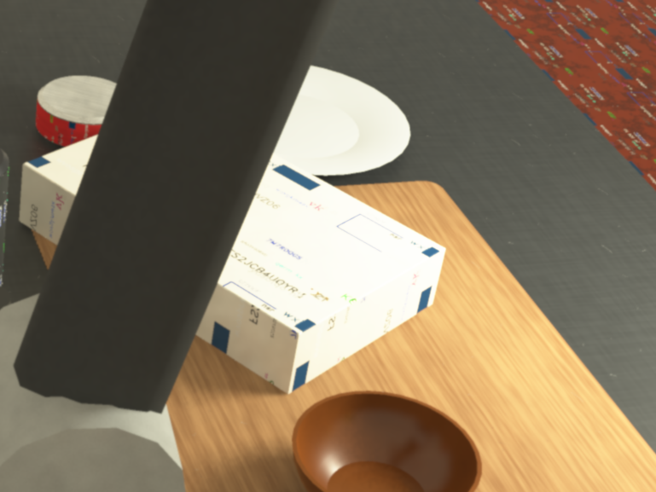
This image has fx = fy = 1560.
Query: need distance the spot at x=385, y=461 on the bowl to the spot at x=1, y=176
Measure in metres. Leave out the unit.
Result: 0.329
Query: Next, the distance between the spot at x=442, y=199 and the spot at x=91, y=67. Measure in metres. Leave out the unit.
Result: 0.368
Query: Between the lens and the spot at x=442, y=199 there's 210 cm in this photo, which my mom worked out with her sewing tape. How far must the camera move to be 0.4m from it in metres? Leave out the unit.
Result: 1.7
